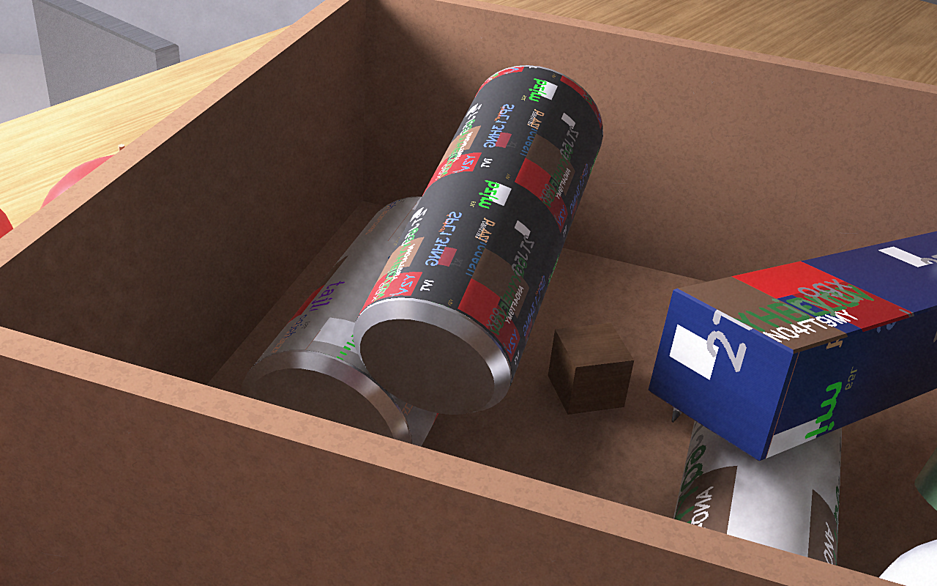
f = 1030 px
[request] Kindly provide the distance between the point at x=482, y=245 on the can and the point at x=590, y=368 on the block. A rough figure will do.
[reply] 4 in
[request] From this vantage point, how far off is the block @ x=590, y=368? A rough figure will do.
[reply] 16 in
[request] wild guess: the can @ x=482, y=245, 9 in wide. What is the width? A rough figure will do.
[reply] 2 in
